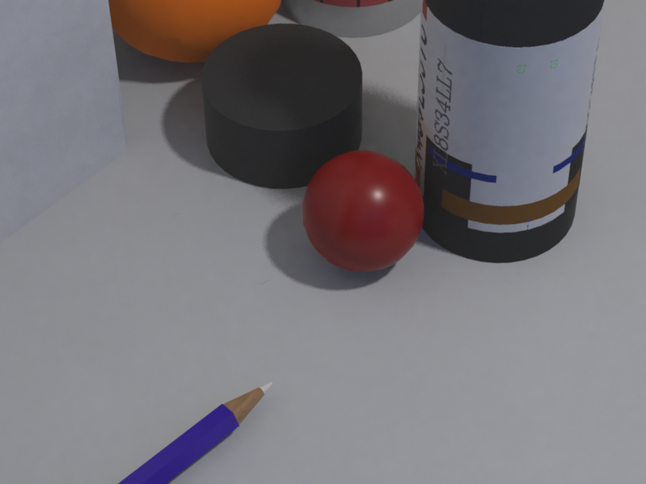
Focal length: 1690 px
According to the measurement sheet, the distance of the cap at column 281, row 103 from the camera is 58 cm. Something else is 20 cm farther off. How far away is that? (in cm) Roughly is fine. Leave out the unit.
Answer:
78
